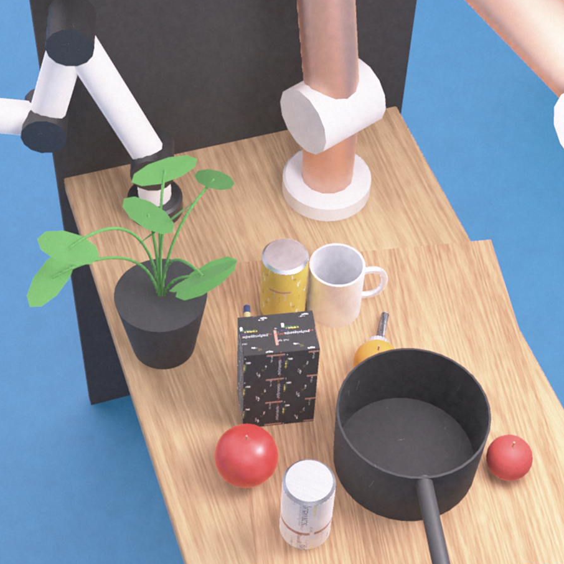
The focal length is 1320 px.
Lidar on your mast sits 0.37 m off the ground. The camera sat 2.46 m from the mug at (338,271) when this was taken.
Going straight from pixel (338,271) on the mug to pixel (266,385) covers 0.35 m.
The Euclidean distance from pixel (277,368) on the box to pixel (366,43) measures 0.8 m.
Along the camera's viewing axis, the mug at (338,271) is 2.46 m out.
